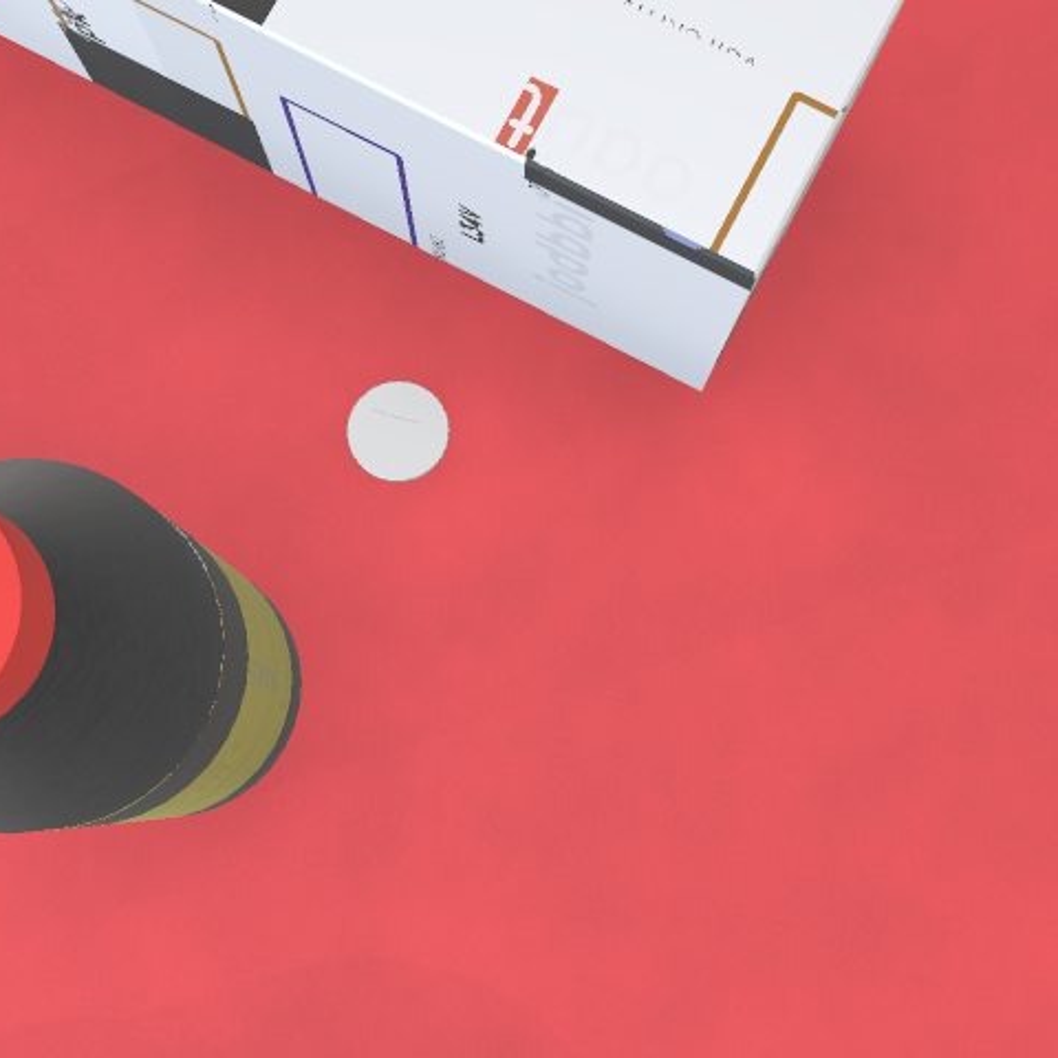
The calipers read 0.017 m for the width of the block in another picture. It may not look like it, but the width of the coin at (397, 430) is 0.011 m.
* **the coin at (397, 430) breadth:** 0.011 m
